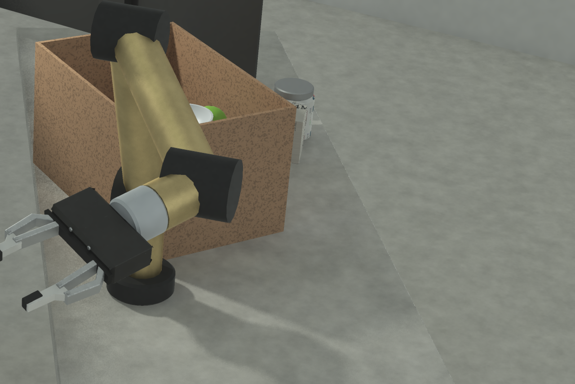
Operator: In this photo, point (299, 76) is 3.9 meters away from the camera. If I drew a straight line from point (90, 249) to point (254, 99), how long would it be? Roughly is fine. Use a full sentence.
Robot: As the crow flies, point (90, 249) to point (254, 99) is 0.6 meters.
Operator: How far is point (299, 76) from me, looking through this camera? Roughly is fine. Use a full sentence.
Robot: The distance between the lens and point (299, 76) is 3.9 meters.
